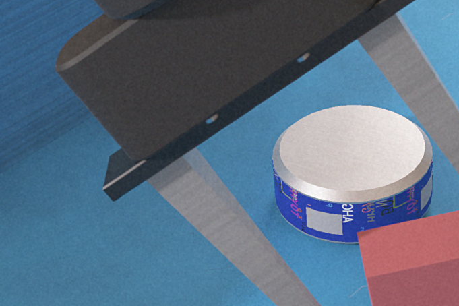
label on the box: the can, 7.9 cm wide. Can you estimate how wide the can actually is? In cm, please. 7.9 cm.
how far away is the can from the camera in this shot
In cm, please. 59.9 cm.
